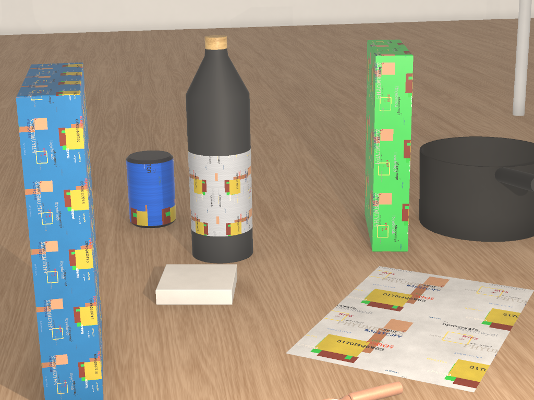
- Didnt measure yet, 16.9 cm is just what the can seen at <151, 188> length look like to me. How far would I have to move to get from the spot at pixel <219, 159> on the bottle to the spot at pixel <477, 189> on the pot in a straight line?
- 38.4 cm or so.
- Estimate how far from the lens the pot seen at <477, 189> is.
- Estimated at 133.8 cm.
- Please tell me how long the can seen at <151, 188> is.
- My estimate is 12.3 cm.
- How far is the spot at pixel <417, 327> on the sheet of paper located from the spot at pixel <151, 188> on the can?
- Estimated: 52.5 cm.
